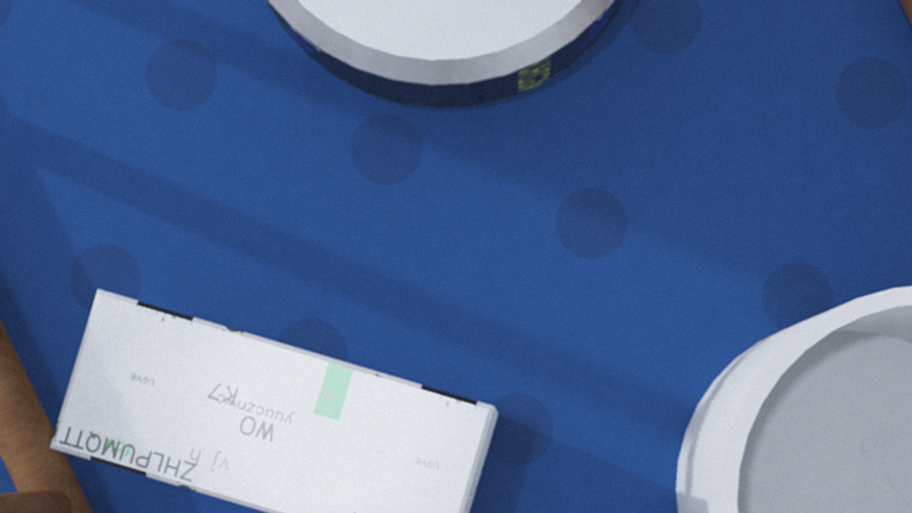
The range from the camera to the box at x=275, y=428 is 327mm.
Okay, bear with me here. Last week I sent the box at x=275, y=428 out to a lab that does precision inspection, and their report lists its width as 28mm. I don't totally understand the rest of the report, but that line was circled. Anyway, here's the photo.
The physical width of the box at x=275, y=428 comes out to 28mm.
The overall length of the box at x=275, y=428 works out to 71mm.
